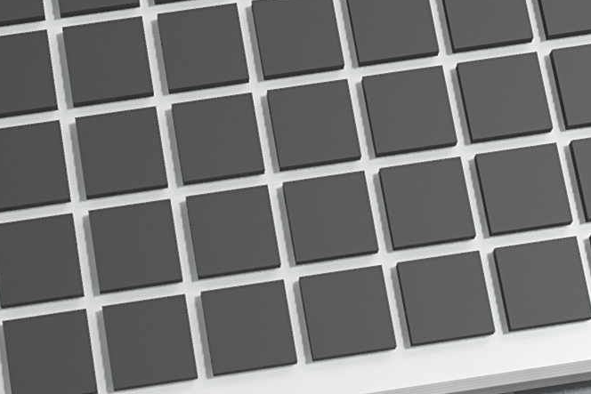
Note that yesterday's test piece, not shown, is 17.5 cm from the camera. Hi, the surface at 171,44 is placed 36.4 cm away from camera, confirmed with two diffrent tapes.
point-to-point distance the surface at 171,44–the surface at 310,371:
6.3 cm
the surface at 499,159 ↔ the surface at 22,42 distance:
8.6 cm
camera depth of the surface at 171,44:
36.4 cm
